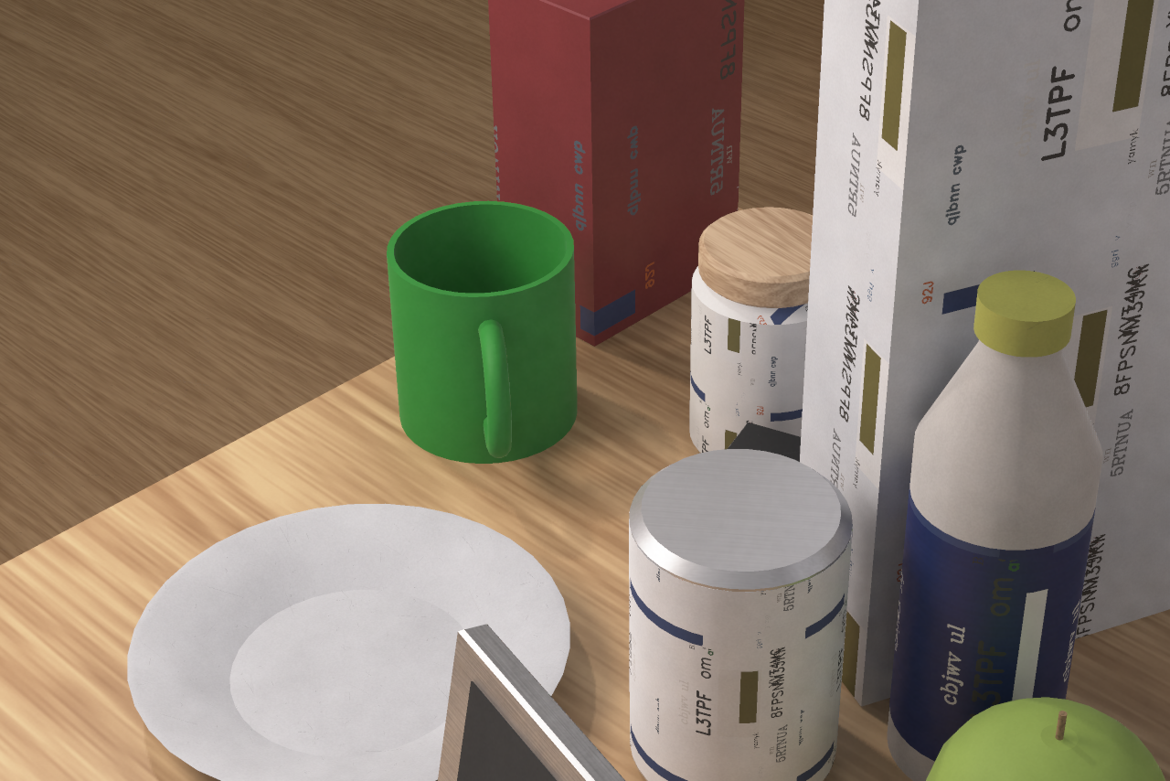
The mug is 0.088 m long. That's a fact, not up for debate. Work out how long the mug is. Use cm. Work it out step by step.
Physical span ≈ 8.8 cm (your figure)
There's nothing to calculate: the length is 8.8 cm.
